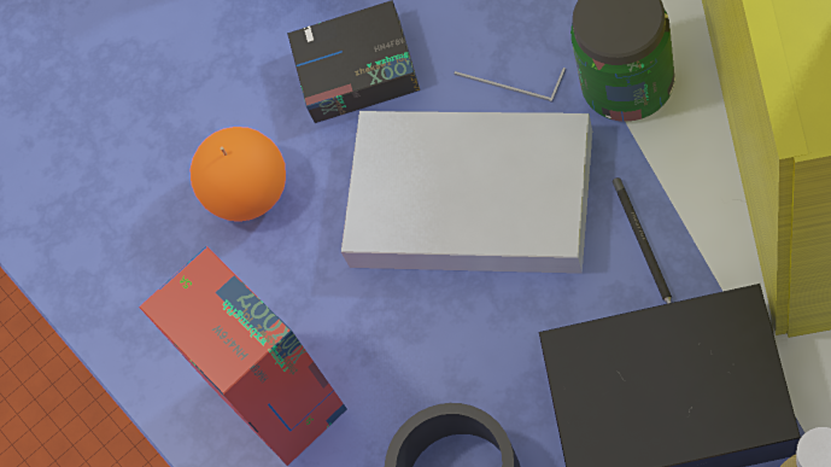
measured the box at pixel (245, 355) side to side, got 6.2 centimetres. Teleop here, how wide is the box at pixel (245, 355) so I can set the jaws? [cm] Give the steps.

Physical size = 6.2 cm (as stated)
Answer: 6.2 cm
